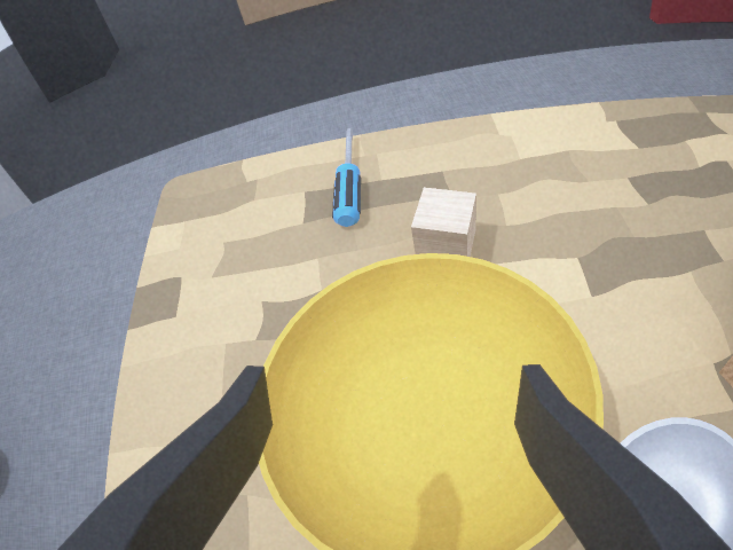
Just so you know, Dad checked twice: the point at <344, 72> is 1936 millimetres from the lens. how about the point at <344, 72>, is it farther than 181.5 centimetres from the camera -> Yes
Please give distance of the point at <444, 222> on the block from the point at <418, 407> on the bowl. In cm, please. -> 11.7 centimetres
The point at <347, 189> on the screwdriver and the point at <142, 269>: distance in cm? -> 19 centimetres
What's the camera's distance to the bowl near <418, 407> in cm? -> 26.9 centimetres
